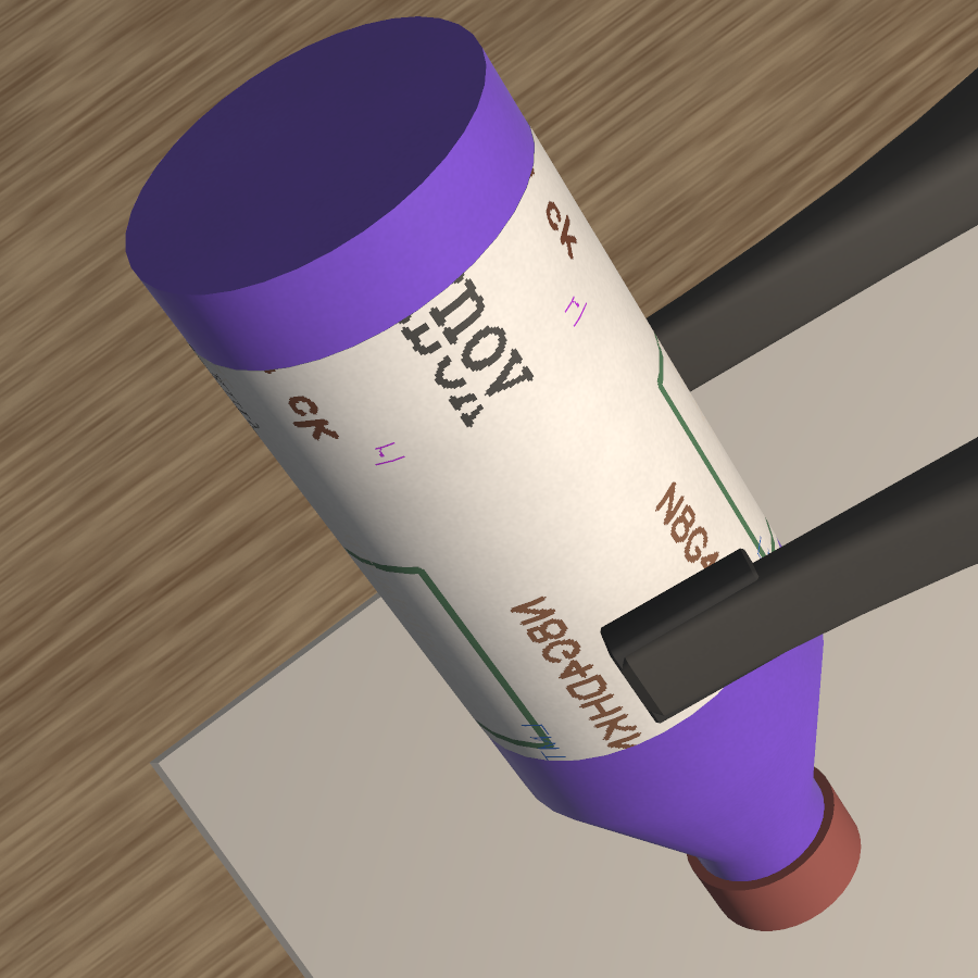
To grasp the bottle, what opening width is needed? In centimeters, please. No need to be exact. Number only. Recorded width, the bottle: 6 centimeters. 6
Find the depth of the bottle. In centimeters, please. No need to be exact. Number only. 38
